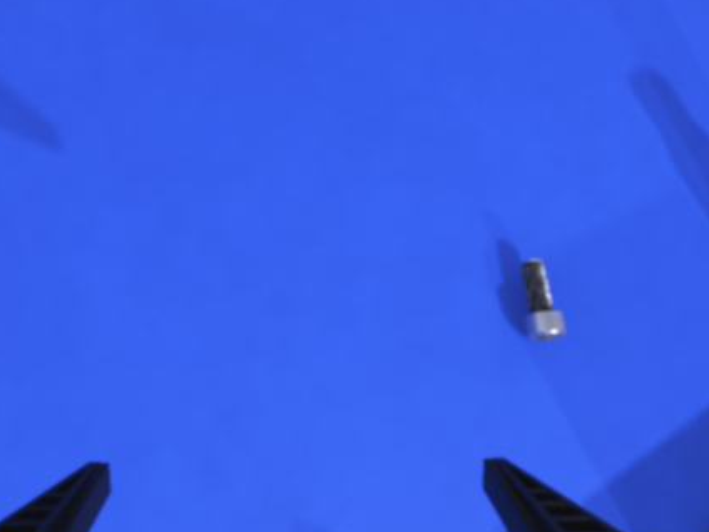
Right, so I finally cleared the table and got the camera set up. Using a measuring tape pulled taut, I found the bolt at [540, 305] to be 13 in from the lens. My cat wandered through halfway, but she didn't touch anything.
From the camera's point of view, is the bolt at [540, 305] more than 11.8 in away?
Yes
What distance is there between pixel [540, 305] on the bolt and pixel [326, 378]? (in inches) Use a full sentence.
A straight line from pixel [540, 305] on the bolt to pixel [326, 378] would be 4.7 in long.
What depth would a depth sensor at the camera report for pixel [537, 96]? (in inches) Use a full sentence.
Along the camera's viewing axis, pixel [537, 96] is 16.1 in out.
